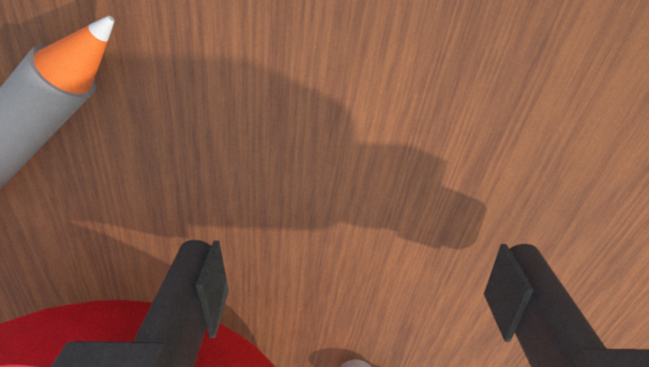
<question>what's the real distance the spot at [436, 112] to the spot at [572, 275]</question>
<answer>3.5 inches</answer>
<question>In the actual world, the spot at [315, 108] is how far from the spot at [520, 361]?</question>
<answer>6 inches</answer>
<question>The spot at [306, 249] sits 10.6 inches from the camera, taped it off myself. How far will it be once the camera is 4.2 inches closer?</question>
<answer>6.4 inches</answer>
